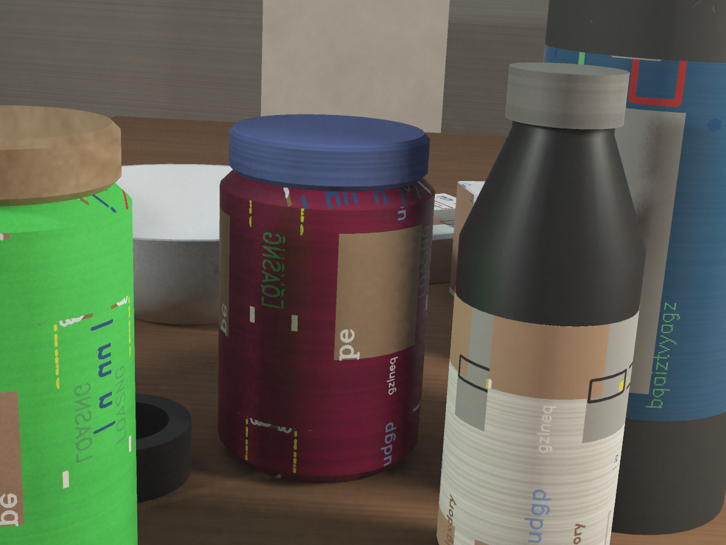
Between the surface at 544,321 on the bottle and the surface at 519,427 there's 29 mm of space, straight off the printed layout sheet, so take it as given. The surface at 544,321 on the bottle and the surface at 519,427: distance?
Straight line: 29 mm.
